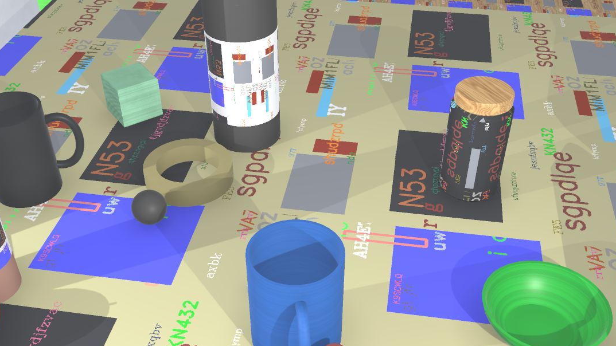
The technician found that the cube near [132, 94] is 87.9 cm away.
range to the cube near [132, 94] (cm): 87.9
